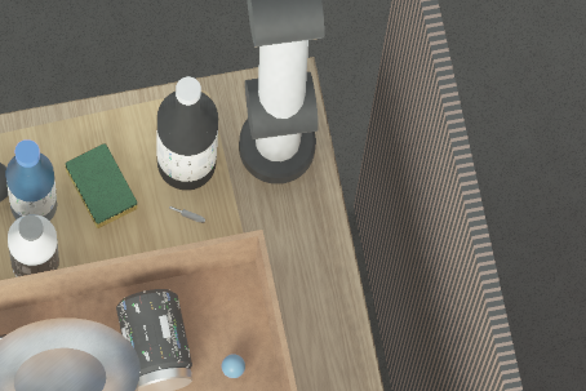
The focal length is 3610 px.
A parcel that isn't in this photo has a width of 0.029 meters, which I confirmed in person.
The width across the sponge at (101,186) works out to 0.06 meters.
